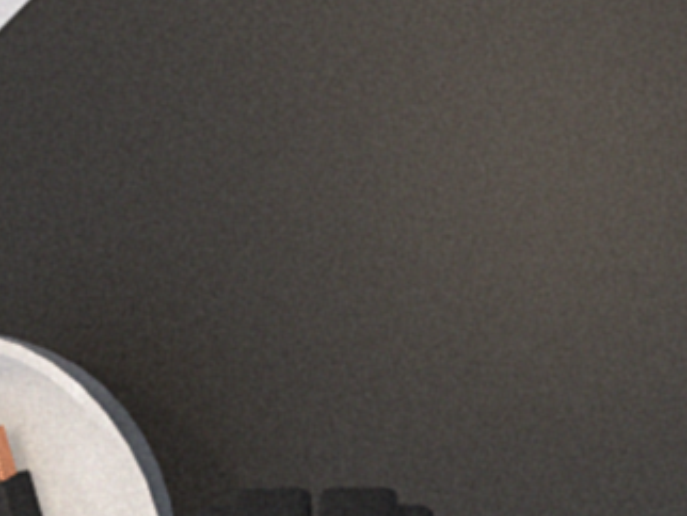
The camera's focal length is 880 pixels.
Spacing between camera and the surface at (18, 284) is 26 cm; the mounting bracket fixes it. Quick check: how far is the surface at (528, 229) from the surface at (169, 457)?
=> Around 11.8 cm.
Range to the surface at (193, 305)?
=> Around 23.8 cm.
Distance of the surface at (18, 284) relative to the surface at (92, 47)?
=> Around 7.2 cm.
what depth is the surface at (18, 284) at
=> 26 cm.
